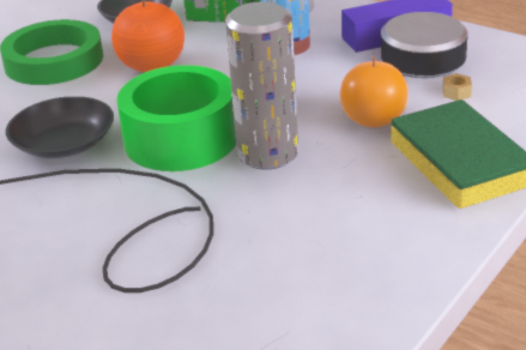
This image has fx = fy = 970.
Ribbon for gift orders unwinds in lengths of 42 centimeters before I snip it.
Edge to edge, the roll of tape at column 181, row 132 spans 9.6 centimeters.
